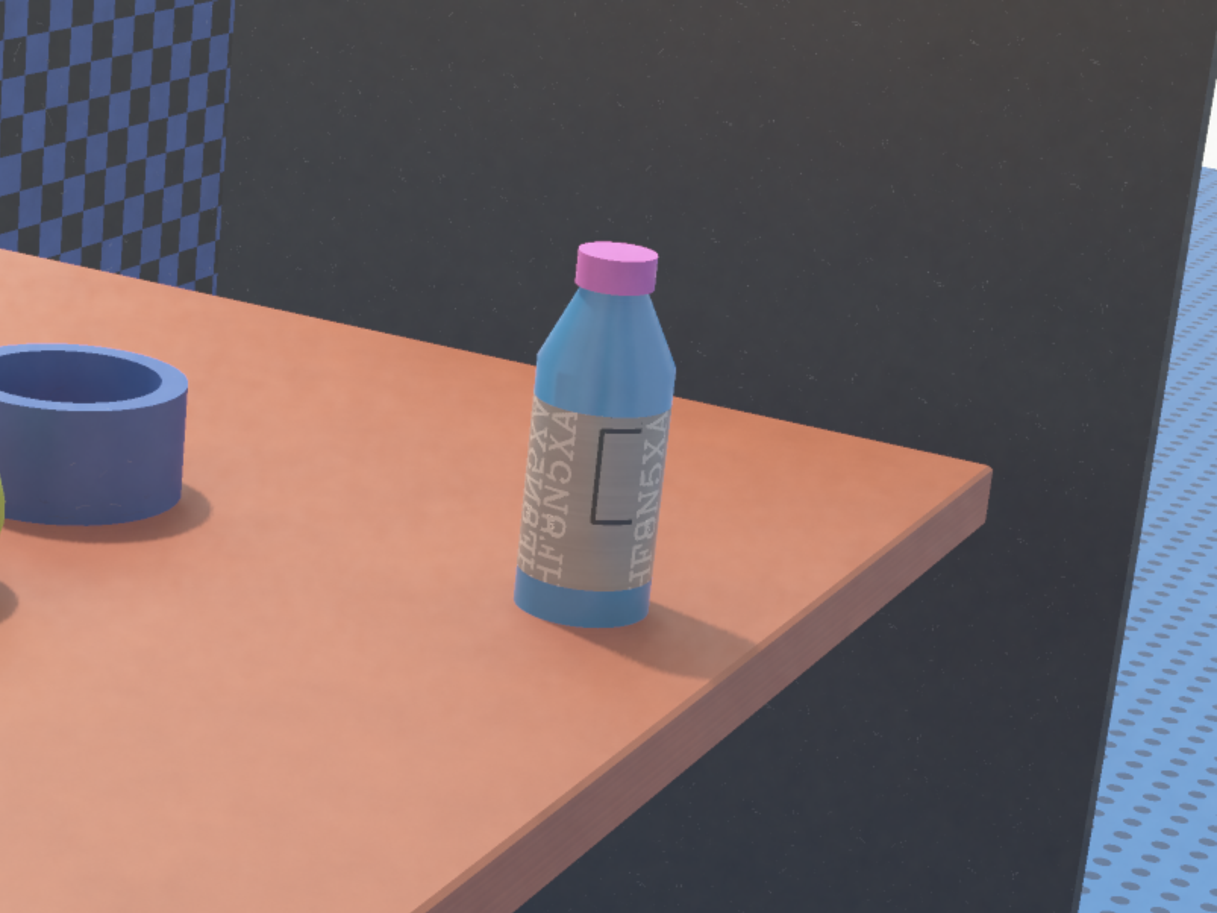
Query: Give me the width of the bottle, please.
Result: Something like 5.1 cm.
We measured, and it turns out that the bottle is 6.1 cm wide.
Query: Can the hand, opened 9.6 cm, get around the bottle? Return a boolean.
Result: True
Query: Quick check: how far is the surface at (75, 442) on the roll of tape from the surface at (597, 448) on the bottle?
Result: I get 25.6 cm.
